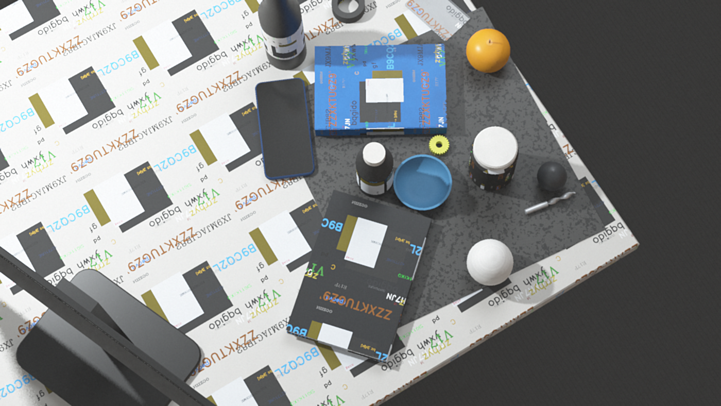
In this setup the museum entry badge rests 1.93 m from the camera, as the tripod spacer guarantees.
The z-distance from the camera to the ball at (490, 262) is 1.93 m.
